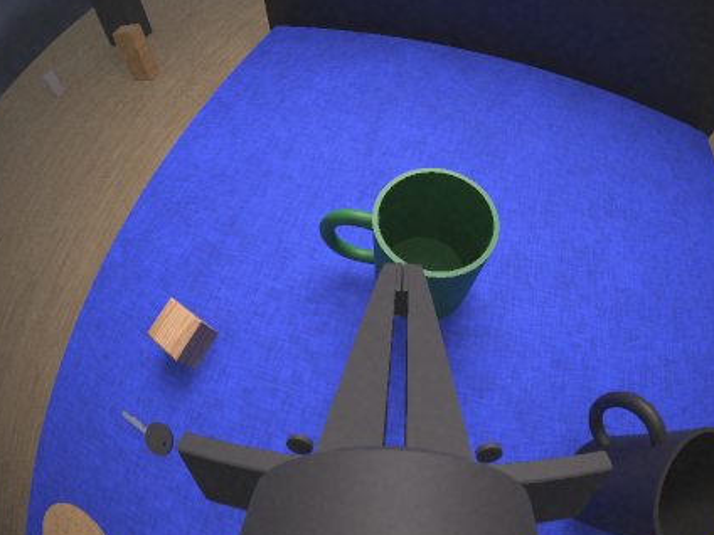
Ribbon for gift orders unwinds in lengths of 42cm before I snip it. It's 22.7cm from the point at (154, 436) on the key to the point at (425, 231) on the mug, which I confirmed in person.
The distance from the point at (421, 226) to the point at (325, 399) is 12.3cm.
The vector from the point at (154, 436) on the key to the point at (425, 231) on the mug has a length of 22.7cm.
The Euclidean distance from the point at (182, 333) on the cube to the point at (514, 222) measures 23.4cm.
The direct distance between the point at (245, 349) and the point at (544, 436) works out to 19.3cm.
